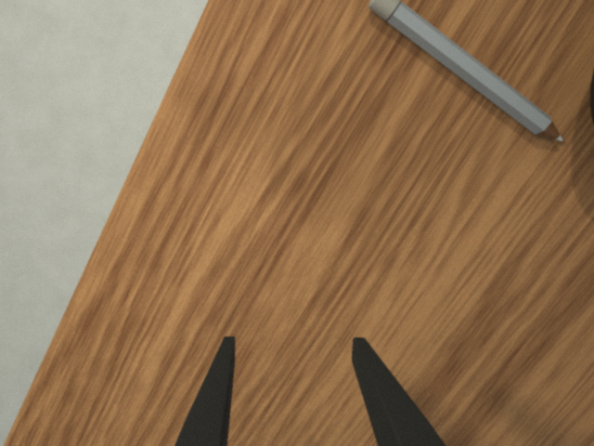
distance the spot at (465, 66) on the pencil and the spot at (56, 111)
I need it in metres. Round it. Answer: 1.14 metres
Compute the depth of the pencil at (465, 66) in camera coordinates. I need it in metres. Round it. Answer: 0.22 metres
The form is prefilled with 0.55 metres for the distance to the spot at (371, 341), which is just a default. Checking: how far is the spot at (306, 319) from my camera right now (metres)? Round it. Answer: 0.26 metres
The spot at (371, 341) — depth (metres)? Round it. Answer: 0.27 metres
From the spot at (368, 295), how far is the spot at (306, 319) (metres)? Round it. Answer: 0.04 metres
